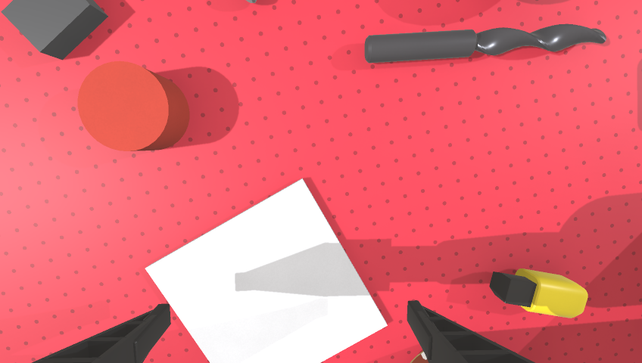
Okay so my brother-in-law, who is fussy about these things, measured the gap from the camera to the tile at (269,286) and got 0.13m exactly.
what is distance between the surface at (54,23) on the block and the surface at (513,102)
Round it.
approx. 0.18m
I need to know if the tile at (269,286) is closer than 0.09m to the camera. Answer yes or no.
no
